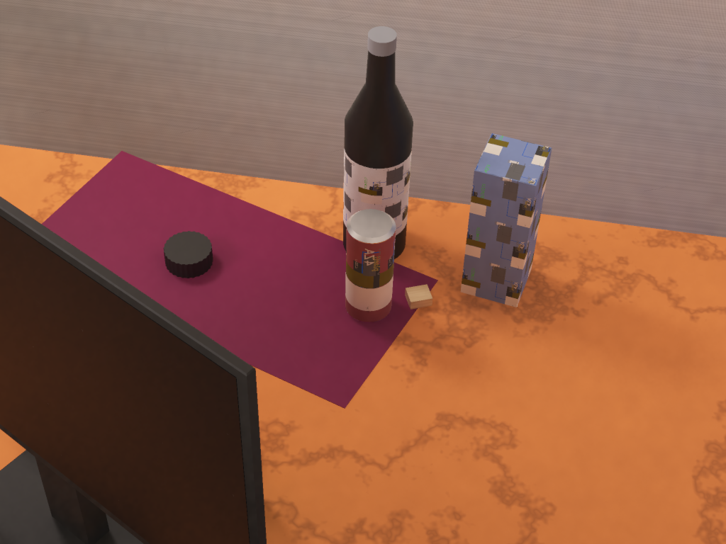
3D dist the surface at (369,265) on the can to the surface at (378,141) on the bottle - 13.5cm.
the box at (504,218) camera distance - 134.2cm.
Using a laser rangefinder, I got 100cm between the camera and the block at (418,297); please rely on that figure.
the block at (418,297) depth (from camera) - 100cm.
